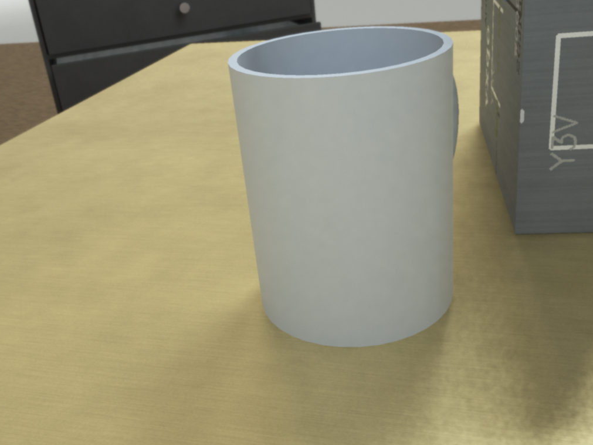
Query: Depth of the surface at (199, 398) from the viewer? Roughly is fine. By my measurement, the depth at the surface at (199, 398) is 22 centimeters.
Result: 22 centimeters
